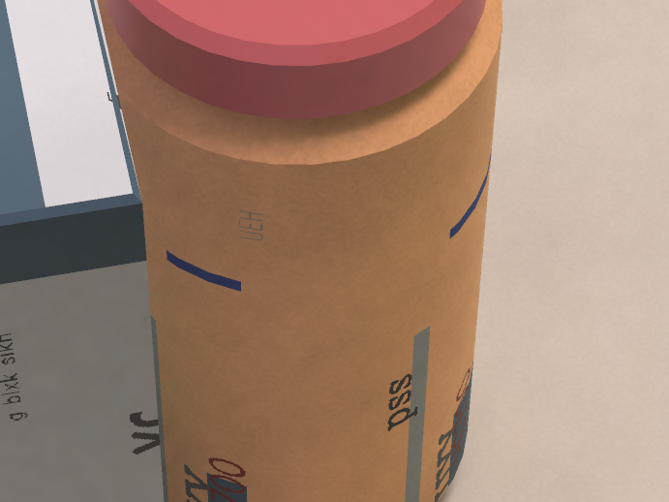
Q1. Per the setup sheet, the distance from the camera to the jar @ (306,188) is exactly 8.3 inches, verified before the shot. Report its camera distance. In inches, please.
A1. 8.3 inches

